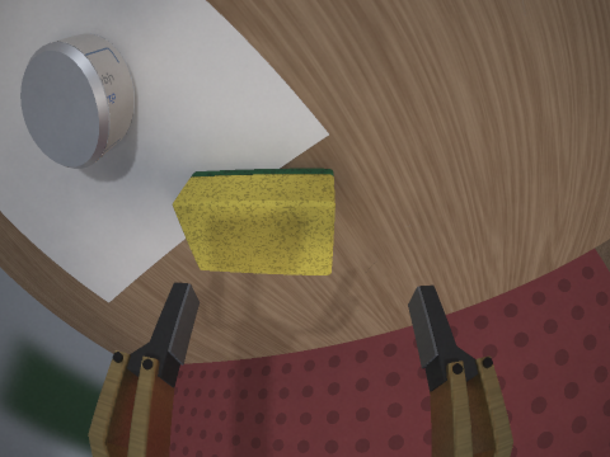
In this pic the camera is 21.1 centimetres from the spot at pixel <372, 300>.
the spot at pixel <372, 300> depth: 21.1 centimetres
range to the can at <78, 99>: 8.1 centimetres
